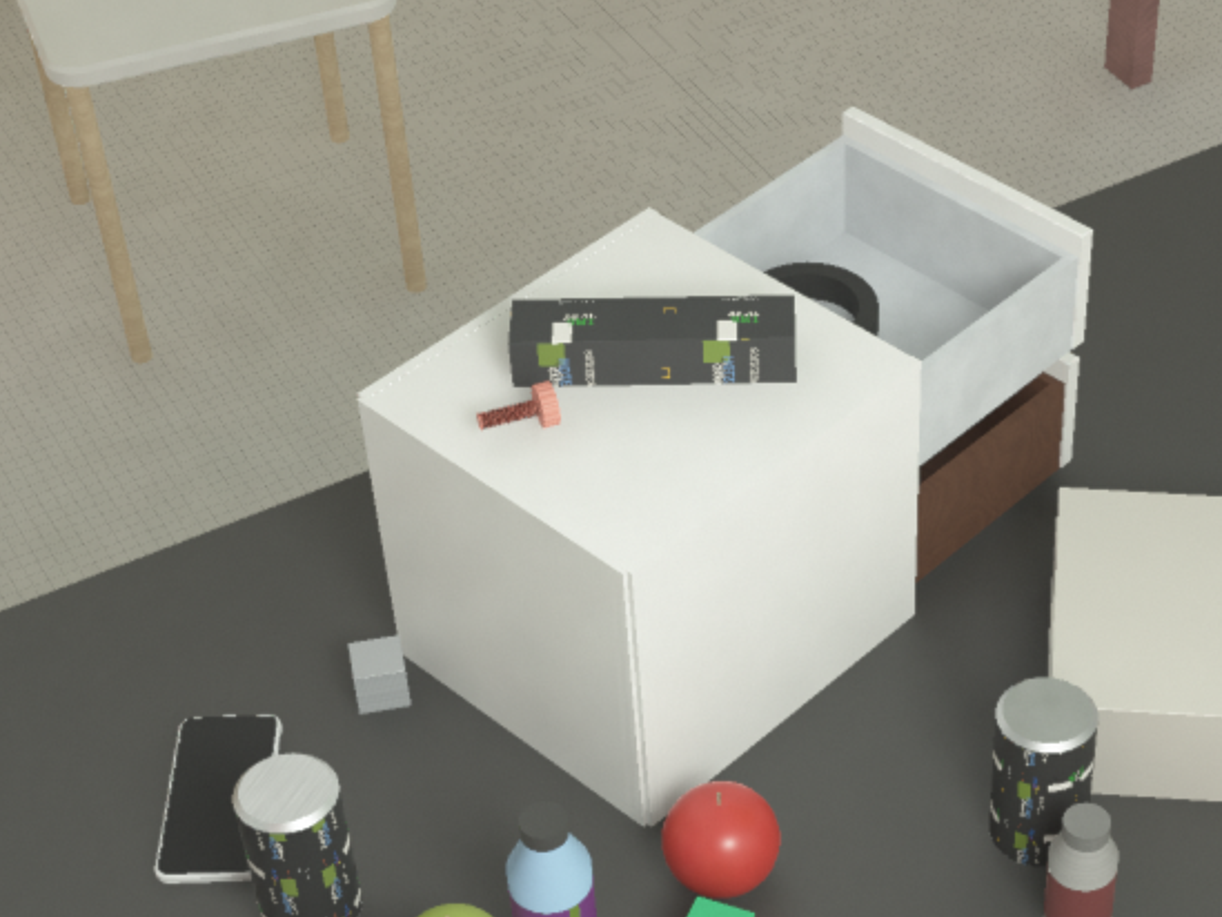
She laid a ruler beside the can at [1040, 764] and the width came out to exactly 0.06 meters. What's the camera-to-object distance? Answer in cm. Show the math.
True size = 6.0 cm (from the question)
Edge pixels: (994, 769), (1092, 775)
Size in pixels = sqrt((1092 - 994)**2 + (775 - 769)**2) = 98 px
Focal length ~ 2690 px
Depth = focal length * true size / size in pixels = 2690 * 6.0 / 98 = 164.7 cm
